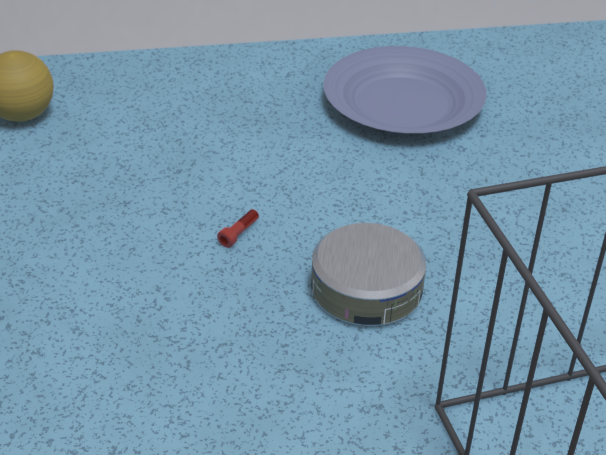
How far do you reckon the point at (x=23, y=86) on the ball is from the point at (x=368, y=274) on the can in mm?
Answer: 370 millimeters.
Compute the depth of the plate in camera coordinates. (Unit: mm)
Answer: 1014 millimeters.
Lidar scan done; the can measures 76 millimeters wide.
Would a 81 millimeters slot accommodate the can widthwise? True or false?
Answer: True.
